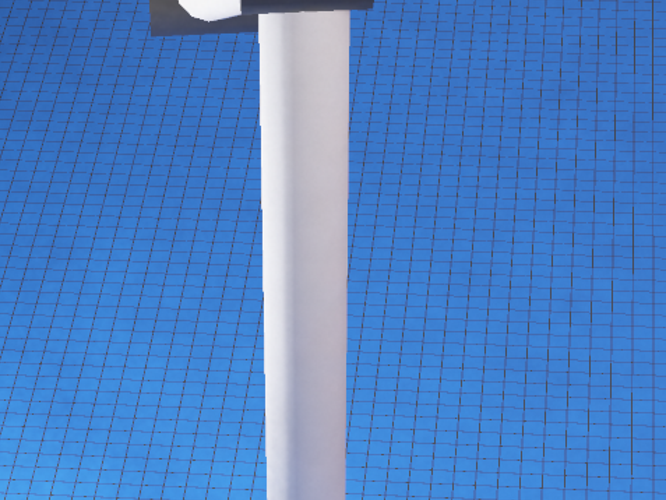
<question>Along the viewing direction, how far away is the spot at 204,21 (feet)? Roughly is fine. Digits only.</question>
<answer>7</answer>
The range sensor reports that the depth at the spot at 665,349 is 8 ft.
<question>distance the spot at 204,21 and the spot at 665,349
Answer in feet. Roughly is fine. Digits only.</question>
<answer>2</answer>
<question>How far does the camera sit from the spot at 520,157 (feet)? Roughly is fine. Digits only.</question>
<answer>9</answer>
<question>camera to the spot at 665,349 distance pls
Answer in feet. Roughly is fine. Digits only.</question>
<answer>8</answer>
